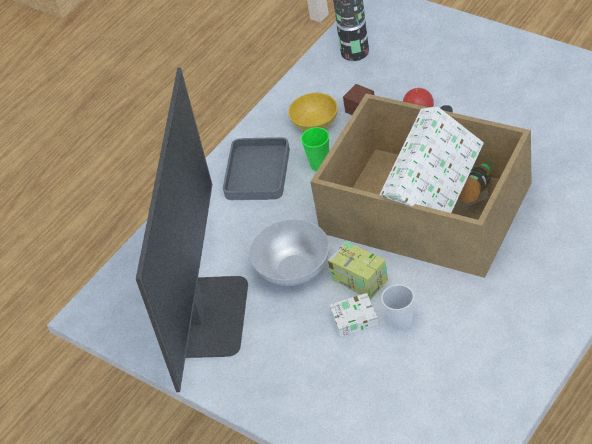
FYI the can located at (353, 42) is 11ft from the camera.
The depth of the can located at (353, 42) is 11ft.
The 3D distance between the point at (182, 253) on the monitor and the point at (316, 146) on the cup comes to 1.8ft.
